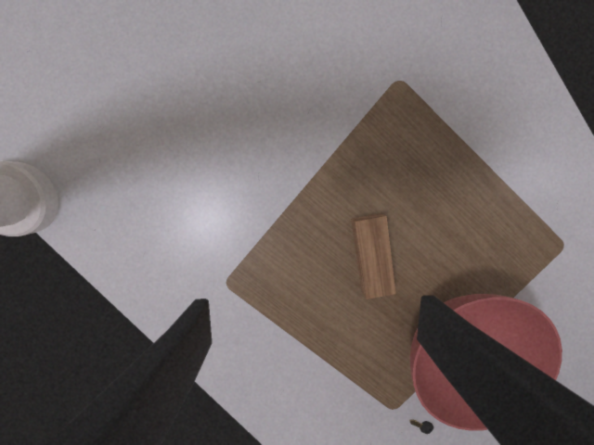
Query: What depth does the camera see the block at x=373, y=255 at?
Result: 32.9 cm
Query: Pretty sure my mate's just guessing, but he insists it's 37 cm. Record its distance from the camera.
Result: 32.9 cm
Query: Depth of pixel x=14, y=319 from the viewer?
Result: 101.5 cm
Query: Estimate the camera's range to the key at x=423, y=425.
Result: 40.2 cm
